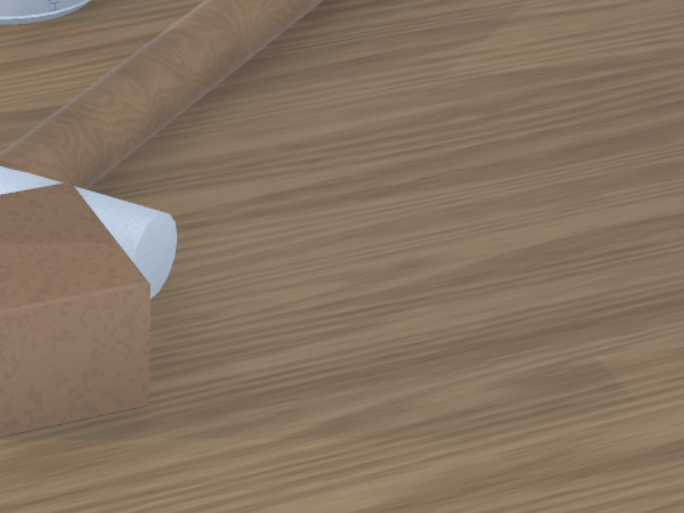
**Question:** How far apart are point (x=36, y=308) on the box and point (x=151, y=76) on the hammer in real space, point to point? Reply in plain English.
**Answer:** The distance is about 17.1 centimeters.

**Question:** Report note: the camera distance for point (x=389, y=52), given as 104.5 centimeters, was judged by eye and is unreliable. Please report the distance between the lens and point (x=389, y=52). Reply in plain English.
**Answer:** It's roughly 97.8 centimeters from the lens.

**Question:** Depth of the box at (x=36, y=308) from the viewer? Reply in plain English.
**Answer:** Estimated at 74.7 centimeters.

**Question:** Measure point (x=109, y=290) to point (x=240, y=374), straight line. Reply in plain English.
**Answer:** 5.8 centimeters

